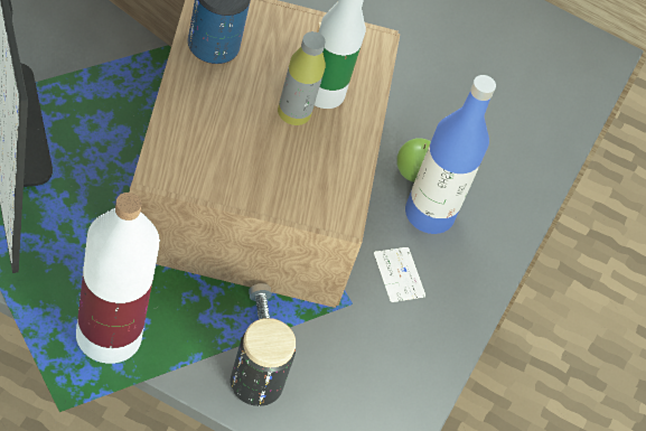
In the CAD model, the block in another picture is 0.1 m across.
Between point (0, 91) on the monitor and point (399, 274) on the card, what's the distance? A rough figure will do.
0.6 m.

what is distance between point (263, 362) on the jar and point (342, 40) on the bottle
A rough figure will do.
0.4 m.

